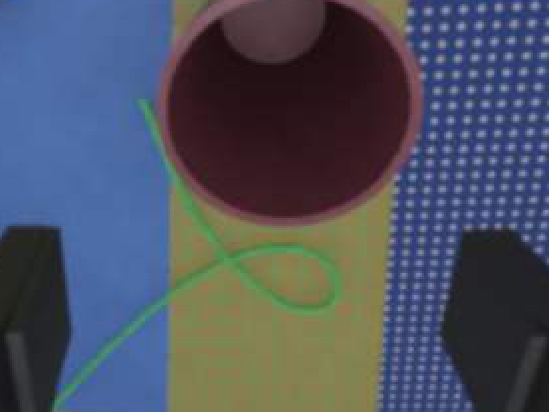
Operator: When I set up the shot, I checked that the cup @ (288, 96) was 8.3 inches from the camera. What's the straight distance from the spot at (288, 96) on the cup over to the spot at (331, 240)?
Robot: The segment joining the spot at (288, 96) on the cup and the spot at (331, 240) has a length of 3.4 inches.
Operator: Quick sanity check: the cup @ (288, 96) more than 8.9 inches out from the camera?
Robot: No
